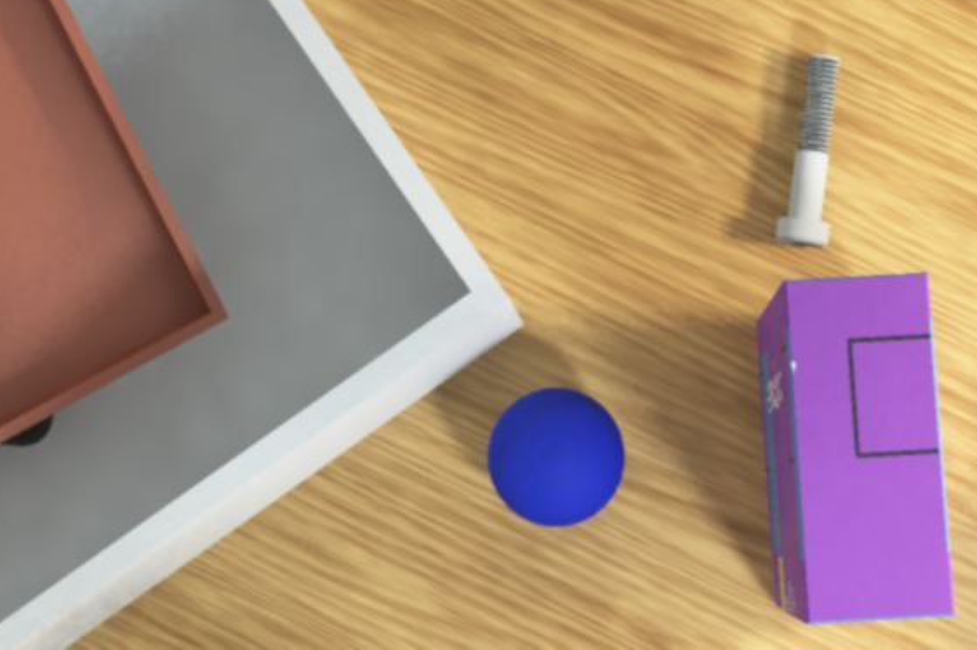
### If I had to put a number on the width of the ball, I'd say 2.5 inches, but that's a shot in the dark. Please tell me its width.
1.8 inches

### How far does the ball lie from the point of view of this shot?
36.1 inches

